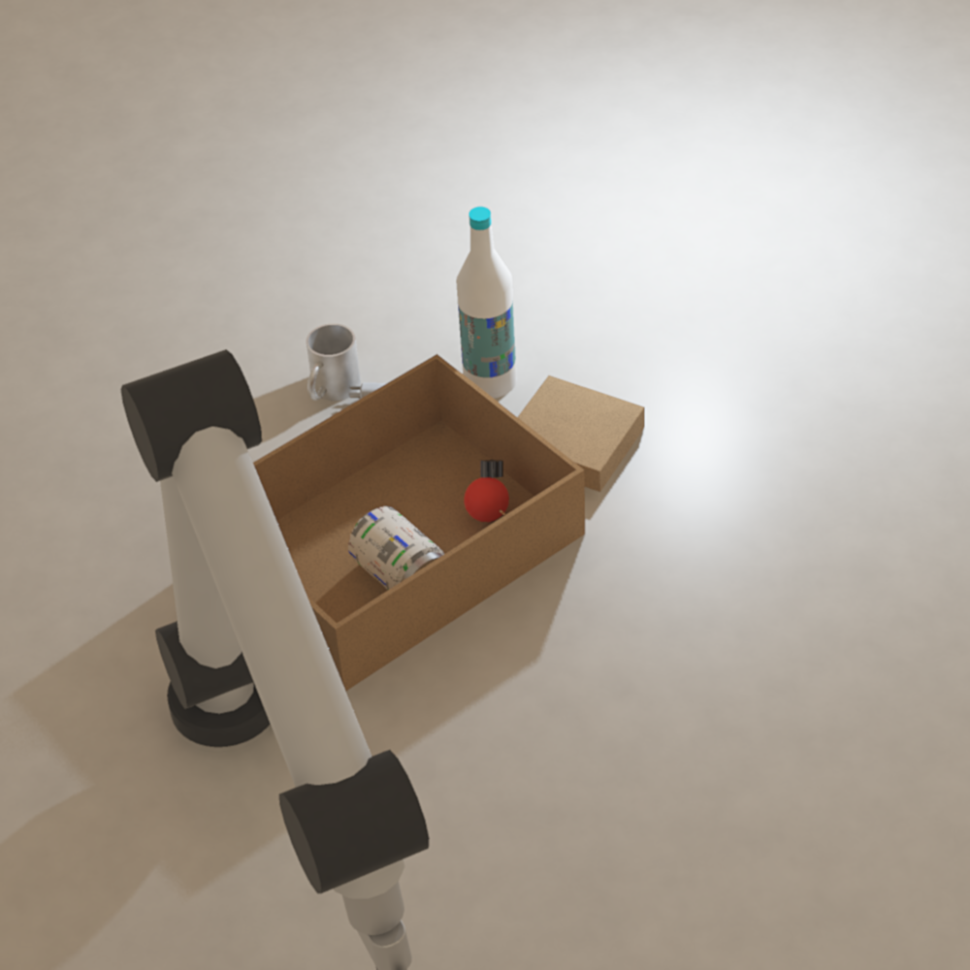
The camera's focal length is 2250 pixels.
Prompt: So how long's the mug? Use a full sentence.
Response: The overall length of the mug works out to 0.11 m.

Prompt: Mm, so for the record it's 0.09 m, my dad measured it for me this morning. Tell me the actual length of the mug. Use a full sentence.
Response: The true length of the mug, not its pixel size, is 0.09 m.

